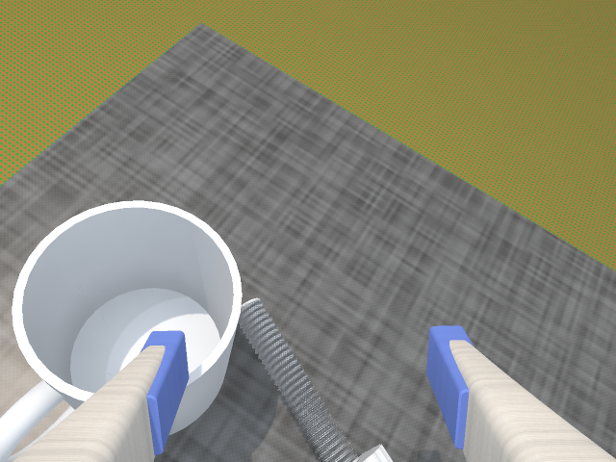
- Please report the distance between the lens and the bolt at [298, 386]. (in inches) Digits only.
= 9.3
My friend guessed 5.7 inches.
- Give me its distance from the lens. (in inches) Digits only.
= 9.3
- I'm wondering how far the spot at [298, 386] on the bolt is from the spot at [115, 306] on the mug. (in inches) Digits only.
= 3.9
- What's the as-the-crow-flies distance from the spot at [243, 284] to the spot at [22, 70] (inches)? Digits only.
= 51.4
